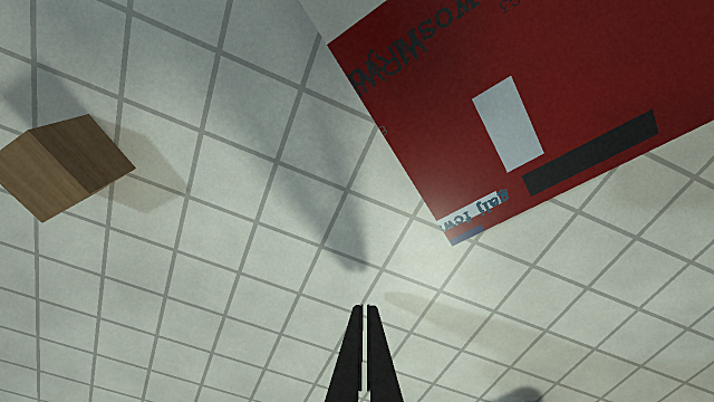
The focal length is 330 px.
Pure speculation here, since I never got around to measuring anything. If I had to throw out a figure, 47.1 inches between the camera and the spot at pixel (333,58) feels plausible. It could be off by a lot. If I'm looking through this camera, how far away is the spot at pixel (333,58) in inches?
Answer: roughly 5 inches
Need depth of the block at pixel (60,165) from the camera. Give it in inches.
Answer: roughly 4.8 inches
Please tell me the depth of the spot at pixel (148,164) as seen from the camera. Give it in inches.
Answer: roughly 5.9 inches
